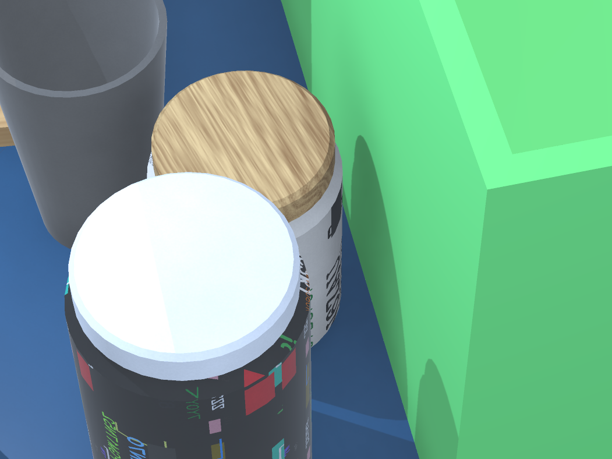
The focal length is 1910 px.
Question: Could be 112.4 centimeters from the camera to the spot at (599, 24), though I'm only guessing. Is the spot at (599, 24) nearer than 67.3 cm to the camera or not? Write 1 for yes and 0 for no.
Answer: 0

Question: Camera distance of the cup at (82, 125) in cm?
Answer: 70.8

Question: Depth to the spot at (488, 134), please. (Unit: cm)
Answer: 54.4

